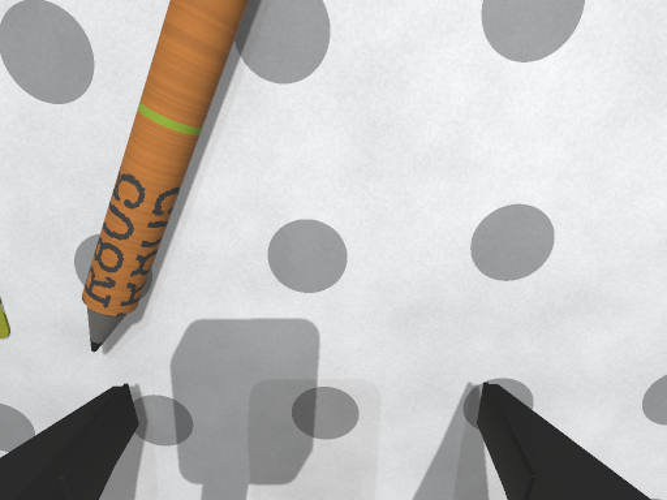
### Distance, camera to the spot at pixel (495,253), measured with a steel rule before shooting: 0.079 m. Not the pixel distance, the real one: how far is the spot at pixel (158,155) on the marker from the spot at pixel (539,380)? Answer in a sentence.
A string stretched from the spot at pixel (158,155) on the marker to the spot at pixel (539,380) would measure 0.092 m.

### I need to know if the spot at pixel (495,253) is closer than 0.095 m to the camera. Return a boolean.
True

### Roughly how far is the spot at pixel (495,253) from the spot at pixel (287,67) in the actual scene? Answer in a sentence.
A string stretched from the spot at pixel (495,253) to the spot at pixel (287,67) would measure 0.053 m.

